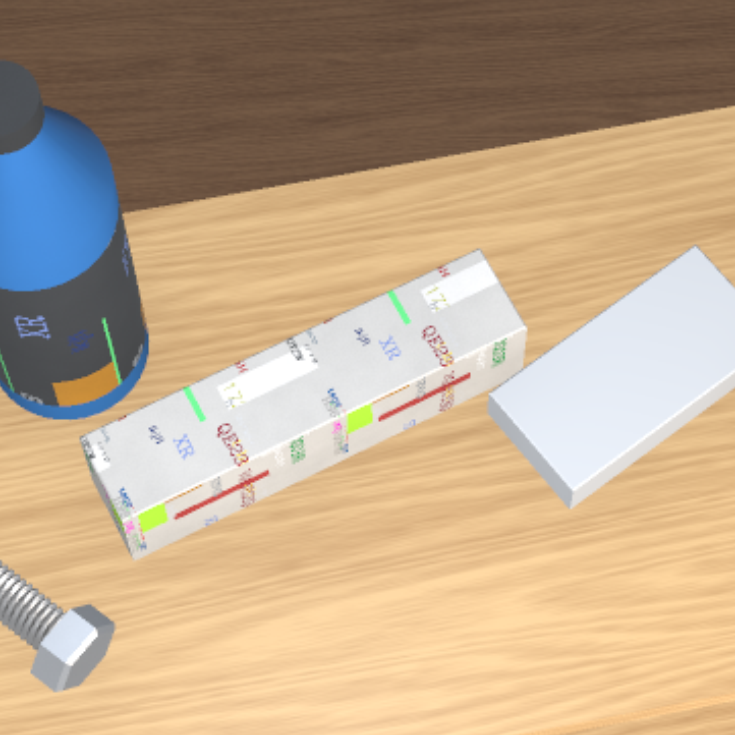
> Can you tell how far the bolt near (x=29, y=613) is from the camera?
98.1 cm.
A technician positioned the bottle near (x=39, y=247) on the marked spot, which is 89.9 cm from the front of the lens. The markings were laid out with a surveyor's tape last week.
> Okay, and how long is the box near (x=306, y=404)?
It's 18.2 cm long.
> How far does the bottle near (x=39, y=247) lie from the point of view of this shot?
I'll go with the given 89.9 cm.
